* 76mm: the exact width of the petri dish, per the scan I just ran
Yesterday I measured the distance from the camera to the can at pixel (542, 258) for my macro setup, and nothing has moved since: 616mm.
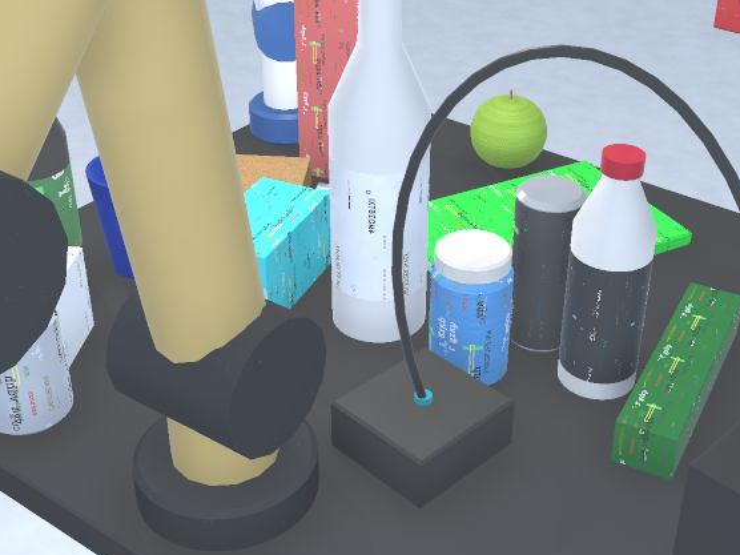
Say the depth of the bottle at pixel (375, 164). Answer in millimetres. 599 mm from the camera.
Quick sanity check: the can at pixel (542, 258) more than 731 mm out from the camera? No
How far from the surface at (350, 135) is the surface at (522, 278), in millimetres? 125 mm
